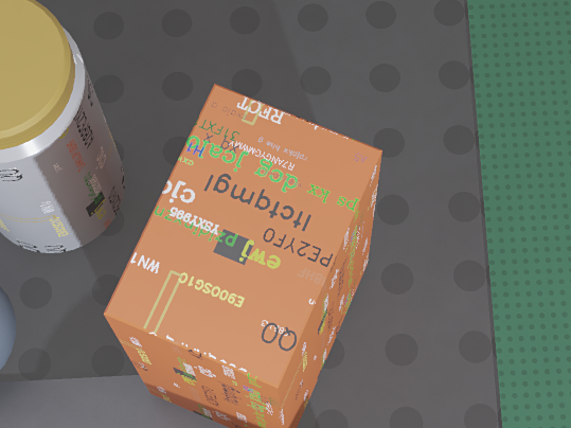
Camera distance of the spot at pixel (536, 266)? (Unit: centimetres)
153.6
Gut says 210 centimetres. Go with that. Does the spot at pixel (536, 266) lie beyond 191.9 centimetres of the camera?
no
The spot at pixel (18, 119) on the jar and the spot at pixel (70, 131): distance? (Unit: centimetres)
3
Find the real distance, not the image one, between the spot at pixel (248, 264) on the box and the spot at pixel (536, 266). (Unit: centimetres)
106.3
